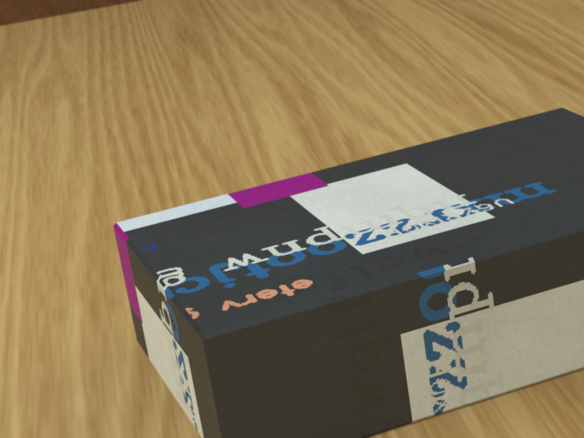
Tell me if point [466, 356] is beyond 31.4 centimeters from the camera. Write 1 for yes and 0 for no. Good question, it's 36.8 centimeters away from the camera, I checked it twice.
1

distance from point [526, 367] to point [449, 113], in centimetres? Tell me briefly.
Straight line: 25.5 centimeters.

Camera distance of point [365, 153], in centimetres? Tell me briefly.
Depth: 58.3 centimeters.

